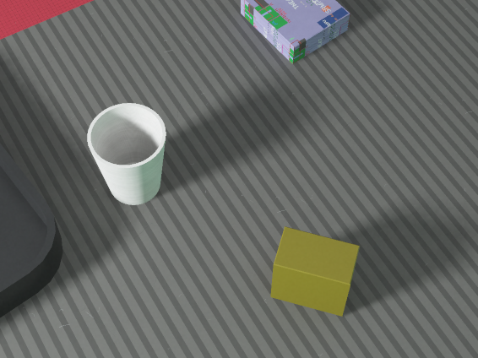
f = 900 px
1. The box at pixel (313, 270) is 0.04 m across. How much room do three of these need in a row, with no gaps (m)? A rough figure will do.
0.12 m
